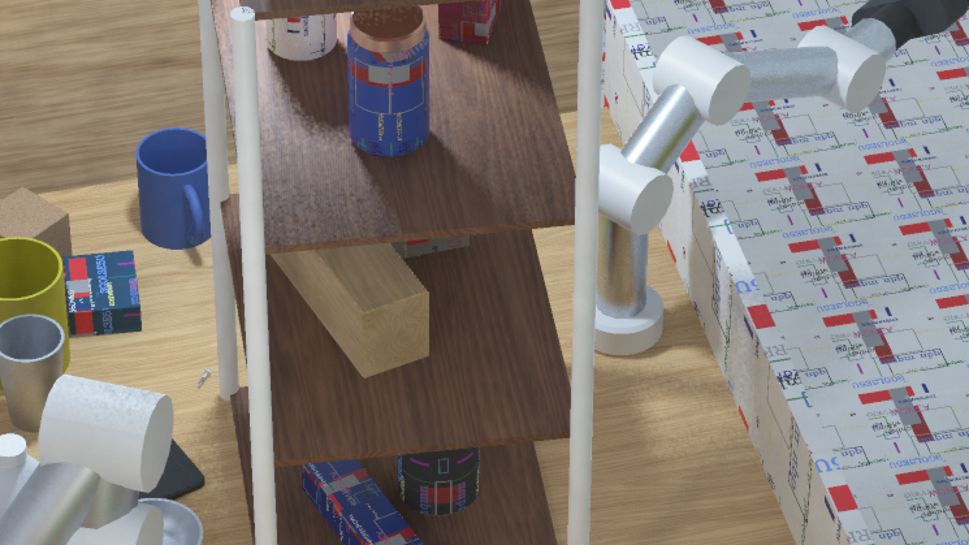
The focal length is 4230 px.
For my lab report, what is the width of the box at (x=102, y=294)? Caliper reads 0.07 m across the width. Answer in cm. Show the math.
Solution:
Physical size ≈ 7.0 cm (from the question)
There's nothing to calculate: the width is 7.0 cm.
